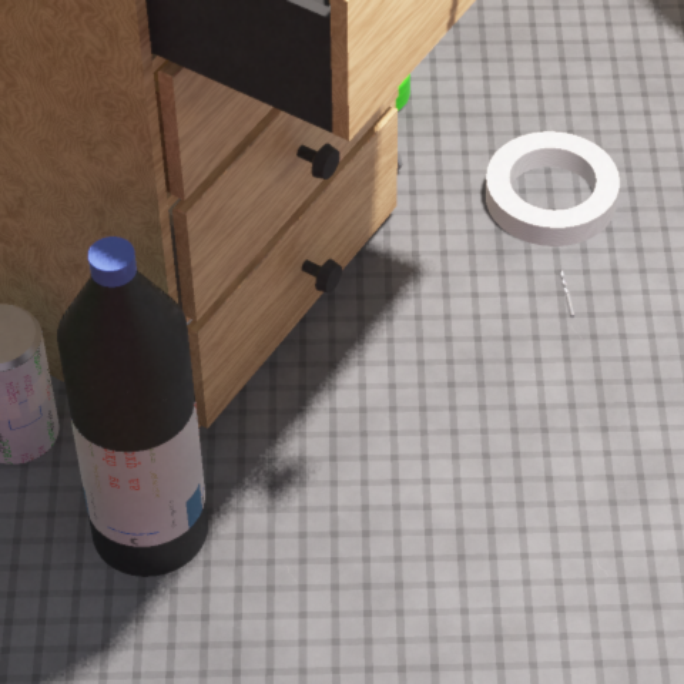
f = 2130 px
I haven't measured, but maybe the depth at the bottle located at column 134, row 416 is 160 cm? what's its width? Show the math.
Distance from the camera ≈ 147.8 cm
Endpoints: (71, 416), (195, 396)
Size in pixels = √((195 − 71)² + (416 − 396)²) = 126 px
Actual size = distance from the camera × size in pixels / focal length = 147.8 × 126 / 2130 = 8.7 cm
